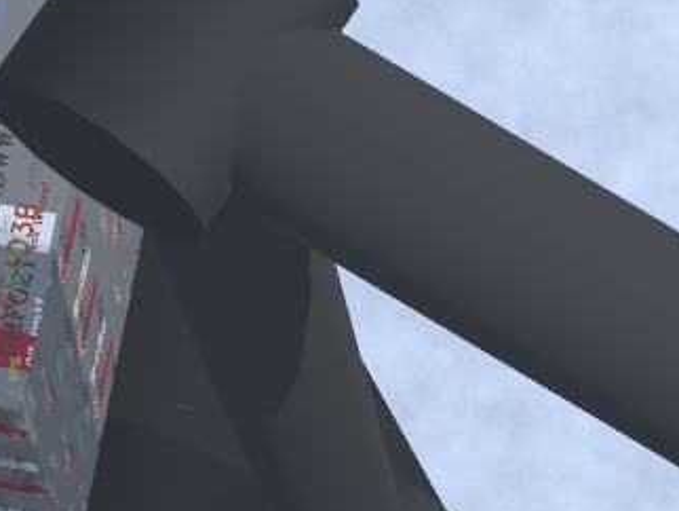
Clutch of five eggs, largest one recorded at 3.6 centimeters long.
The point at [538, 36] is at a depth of 238.1 centimeters.
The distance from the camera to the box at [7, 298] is 101.9 centimeters.
